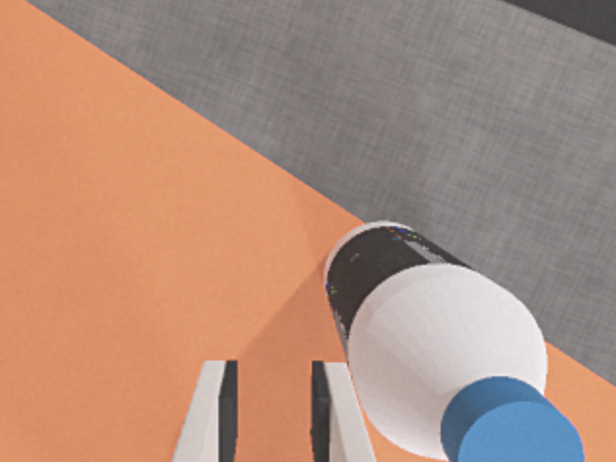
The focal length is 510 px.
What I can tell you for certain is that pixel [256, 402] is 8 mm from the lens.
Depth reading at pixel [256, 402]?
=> About 294 mm, going by the photo. Is 8 mm a typo?
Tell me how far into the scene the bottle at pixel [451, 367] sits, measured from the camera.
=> 147 mm
